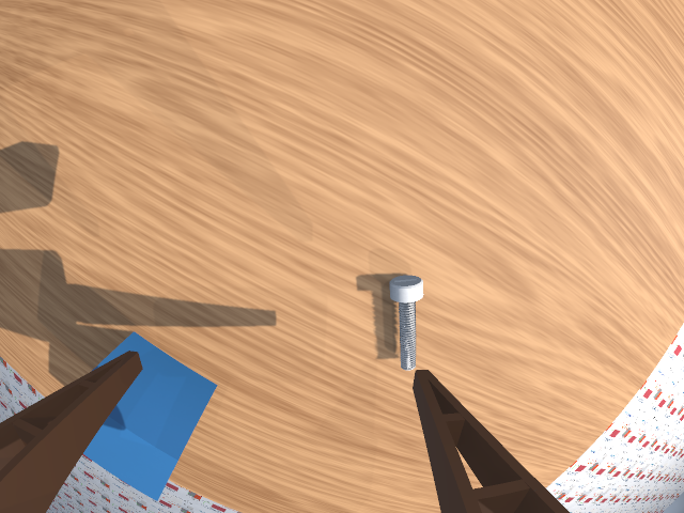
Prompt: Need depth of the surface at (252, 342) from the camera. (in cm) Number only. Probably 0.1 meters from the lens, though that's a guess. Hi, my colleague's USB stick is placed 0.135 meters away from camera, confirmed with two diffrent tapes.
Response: 12.4

